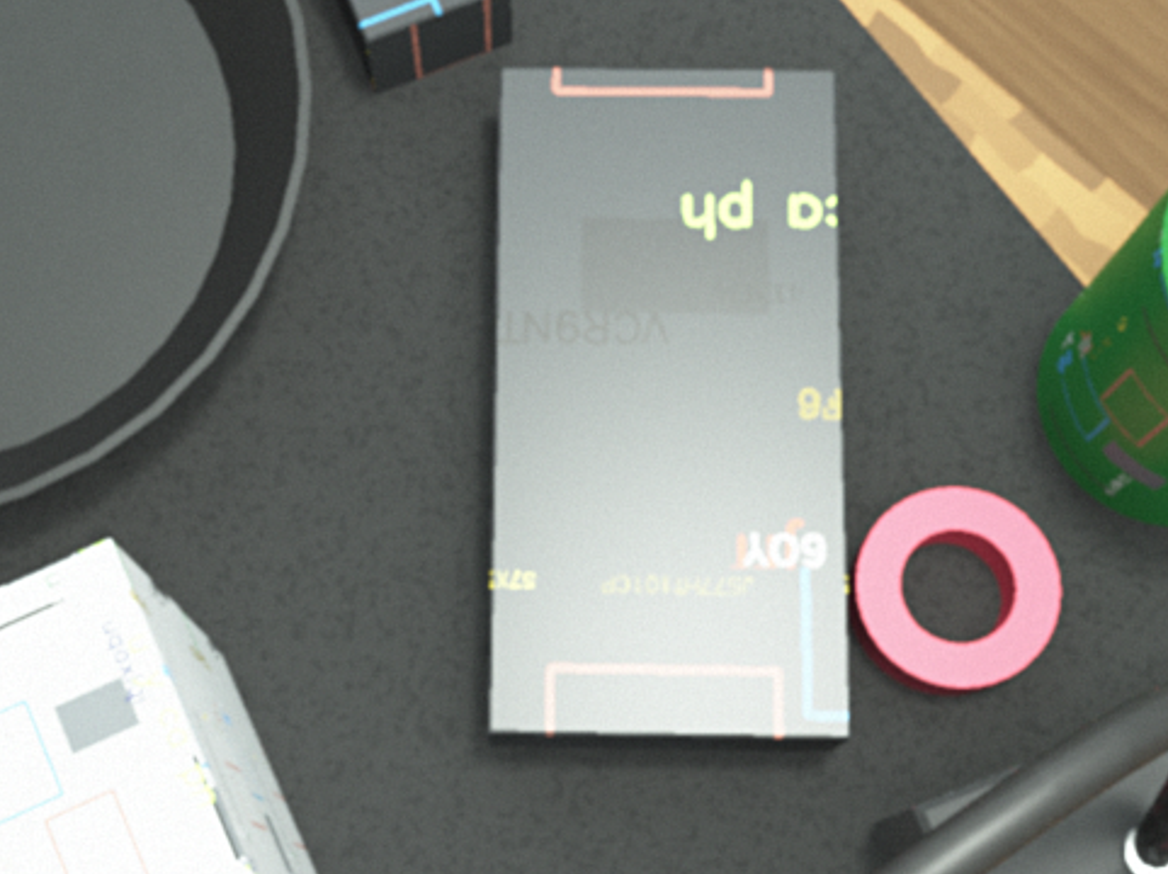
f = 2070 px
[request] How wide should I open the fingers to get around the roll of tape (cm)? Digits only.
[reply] 5.7
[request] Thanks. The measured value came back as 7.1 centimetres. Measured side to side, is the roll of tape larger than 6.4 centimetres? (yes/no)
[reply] yes
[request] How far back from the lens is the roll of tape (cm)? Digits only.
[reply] 70.2
